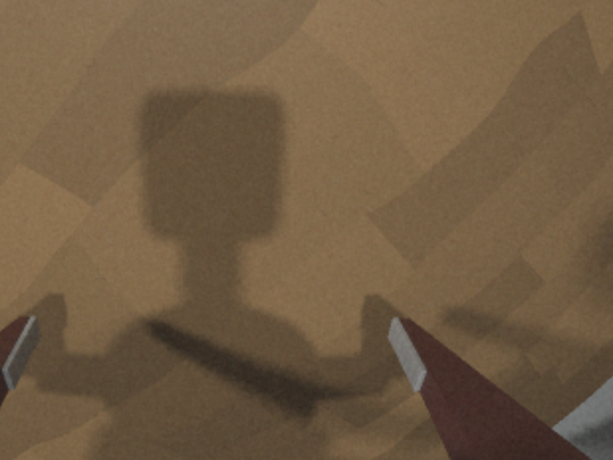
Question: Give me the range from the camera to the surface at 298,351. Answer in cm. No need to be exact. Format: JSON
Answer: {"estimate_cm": 13}

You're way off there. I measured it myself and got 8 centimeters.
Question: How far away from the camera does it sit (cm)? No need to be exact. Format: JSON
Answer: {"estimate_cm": 8}

